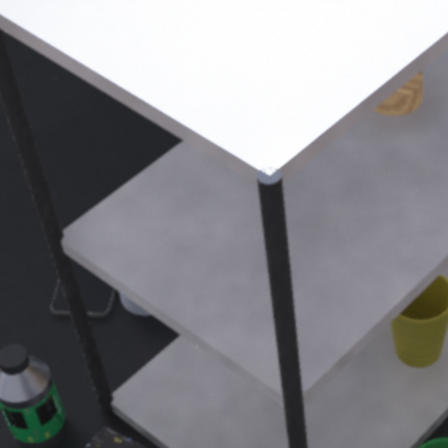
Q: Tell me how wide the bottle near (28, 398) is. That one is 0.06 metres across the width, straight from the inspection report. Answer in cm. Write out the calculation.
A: Real size ≈ 6.0 cm (your figure)
There's nothing to calculate: the width is 6.0 cm.
